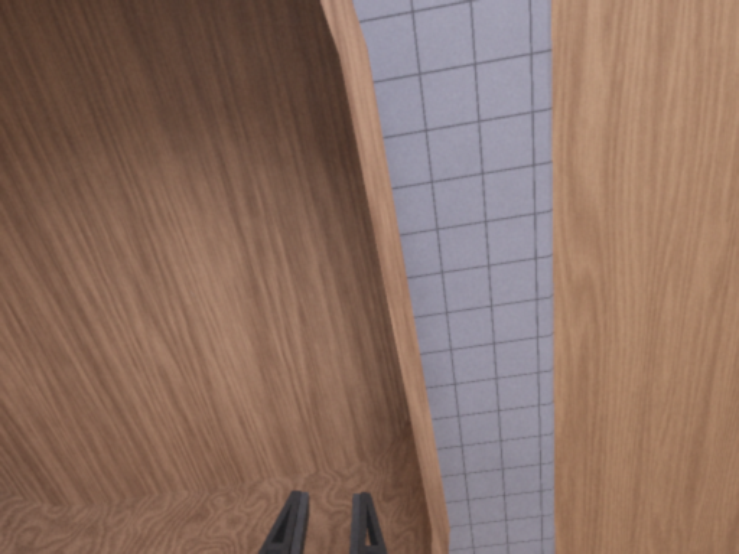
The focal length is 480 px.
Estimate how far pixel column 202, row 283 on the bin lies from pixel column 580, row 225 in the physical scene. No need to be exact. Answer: About 38 inches.
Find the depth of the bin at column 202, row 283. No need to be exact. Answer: About 7 inches.
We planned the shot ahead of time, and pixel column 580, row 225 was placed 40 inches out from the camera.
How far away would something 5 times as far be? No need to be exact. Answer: 200 inches.
